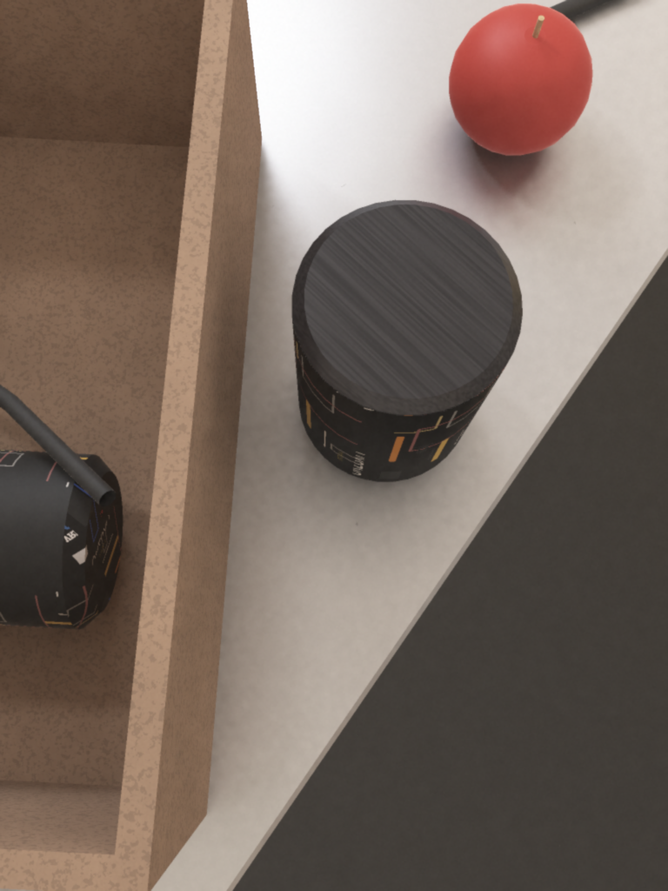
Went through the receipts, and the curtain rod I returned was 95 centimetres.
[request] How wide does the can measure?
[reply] 7.2 centimetres
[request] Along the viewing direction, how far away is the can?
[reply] 26.7 centimetres
